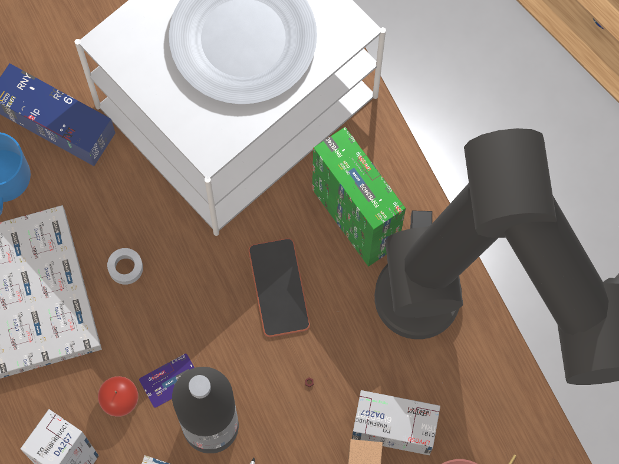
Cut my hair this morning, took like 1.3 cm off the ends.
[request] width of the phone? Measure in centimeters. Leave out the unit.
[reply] 8
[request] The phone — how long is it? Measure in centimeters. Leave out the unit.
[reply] 15
